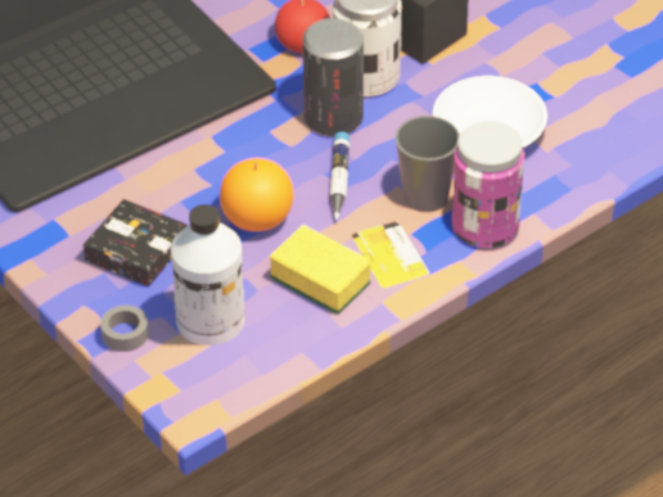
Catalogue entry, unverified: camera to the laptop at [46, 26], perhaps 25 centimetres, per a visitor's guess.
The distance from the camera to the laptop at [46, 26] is 286 centimetres.
